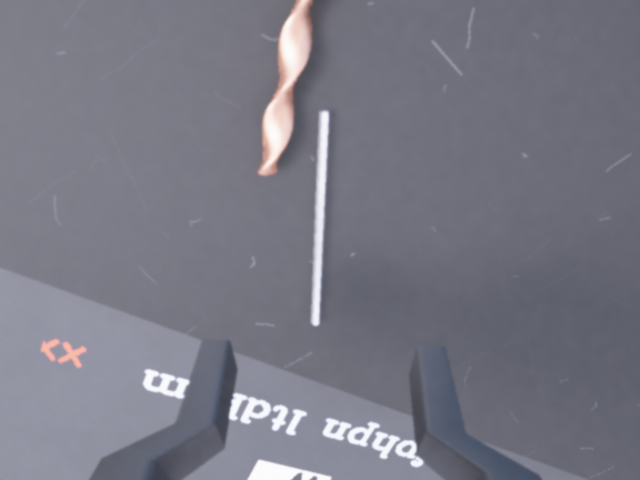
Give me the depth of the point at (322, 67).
~14.5 centimetres

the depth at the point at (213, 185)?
~15.8 centimetres

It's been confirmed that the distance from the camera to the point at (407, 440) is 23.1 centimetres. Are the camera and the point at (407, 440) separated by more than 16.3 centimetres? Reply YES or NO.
YES

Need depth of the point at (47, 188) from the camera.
~16.2 centimetres

